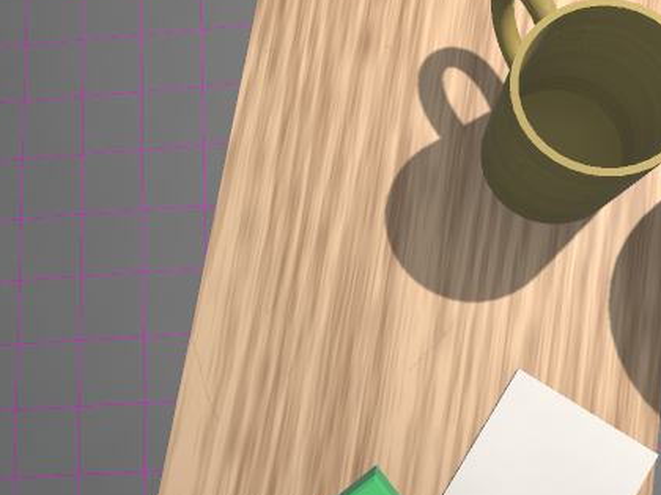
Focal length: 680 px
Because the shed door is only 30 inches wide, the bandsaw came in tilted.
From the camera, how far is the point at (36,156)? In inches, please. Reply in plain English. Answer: It's roughly 13.6 inches from the lens.
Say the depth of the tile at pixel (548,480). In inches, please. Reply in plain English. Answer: Close to 11.6 inches.
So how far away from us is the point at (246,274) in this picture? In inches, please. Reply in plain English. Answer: That's 12.8 inches.
